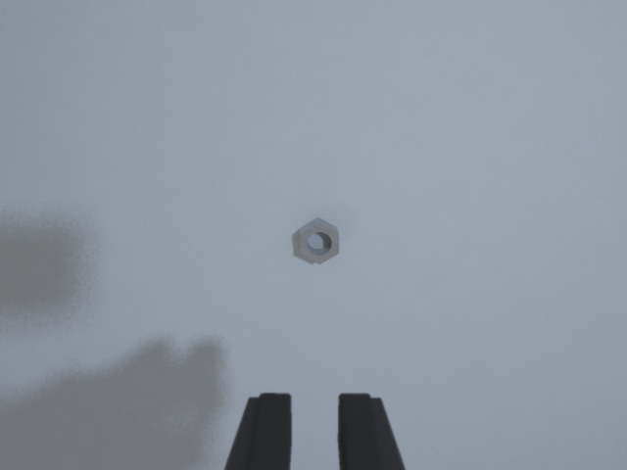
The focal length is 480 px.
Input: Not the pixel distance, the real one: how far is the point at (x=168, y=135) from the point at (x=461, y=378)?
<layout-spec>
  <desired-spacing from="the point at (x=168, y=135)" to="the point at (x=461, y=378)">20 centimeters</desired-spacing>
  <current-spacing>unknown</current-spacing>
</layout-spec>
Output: ~20.9 centimeters
